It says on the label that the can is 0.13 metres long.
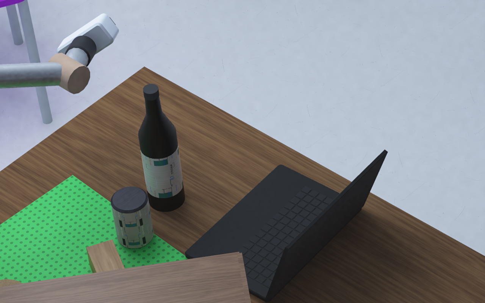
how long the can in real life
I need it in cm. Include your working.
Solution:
True size = 13.0 cm (your figure)
There's nothing to calculate: the length is 13.0 cm.
